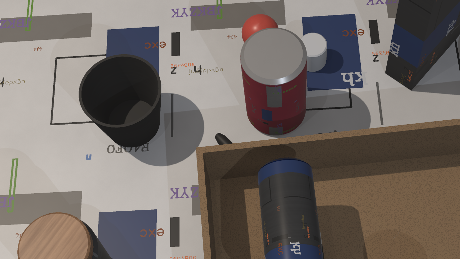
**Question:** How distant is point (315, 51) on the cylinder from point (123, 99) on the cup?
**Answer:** 8.7 inches

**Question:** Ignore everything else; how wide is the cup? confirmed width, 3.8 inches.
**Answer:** 3.8 inches

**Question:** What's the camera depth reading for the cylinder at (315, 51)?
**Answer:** 35.4 inches

